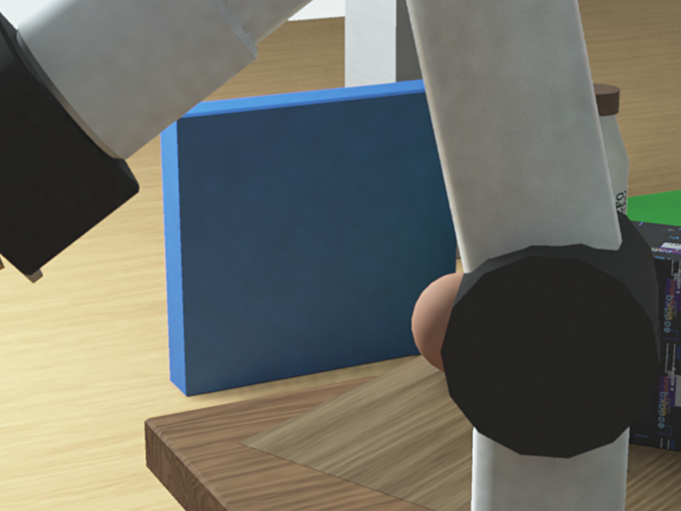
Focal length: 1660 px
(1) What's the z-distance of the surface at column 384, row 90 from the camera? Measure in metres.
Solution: Approximately 2.519 metres.
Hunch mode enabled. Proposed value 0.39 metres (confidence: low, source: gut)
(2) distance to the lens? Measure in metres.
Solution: Approximately 2.519 metres.
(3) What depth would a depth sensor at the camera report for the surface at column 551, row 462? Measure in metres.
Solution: Approximately 0.595 metres.
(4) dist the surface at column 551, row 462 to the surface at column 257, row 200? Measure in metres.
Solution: Approximately 1.875 metres.
